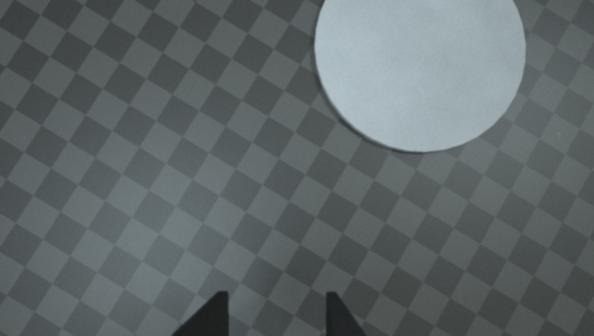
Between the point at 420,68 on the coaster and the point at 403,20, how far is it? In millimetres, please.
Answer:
~22 millimetres
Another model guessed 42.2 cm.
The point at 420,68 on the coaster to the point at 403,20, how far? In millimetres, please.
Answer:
~22 millimetres
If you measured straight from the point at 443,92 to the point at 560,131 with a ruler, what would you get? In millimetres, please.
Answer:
~55 millimetres
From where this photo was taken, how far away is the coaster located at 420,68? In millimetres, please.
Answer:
~189 millimetres
